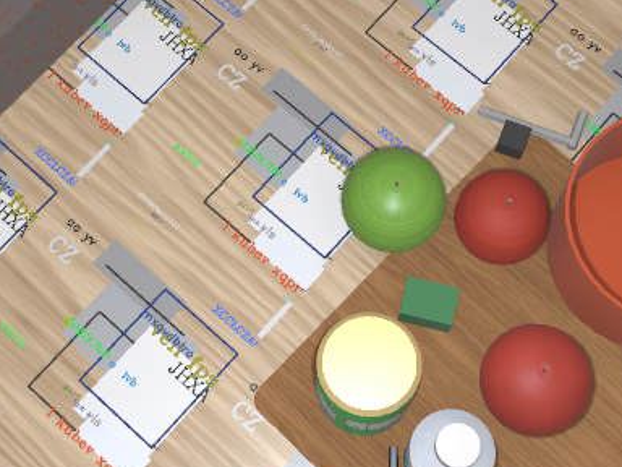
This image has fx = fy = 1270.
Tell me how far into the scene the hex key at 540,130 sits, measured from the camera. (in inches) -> 41.3
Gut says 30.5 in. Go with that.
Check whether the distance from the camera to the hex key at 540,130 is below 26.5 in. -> no
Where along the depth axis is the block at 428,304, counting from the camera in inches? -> 38.8
